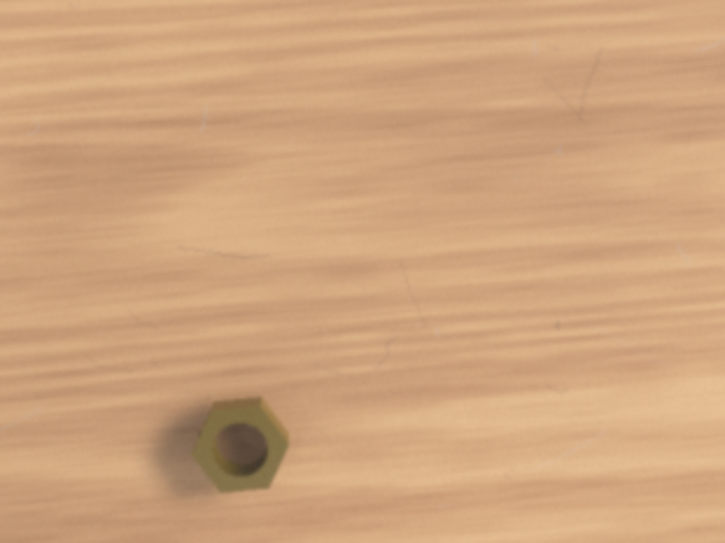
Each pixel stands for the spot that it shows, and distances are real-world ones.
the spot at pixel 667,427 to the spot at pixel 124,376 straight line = 128 millimetres
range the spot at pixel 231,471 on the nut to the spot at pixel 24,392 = 52 millimetres
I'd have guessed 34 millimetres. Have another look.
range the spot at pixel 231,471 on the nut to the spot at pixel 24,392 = 52 millimetres
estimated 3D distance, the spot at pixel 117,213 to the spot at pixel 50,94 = 30 millimetres
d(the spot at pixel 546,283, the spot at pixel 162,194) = 90 millimetres
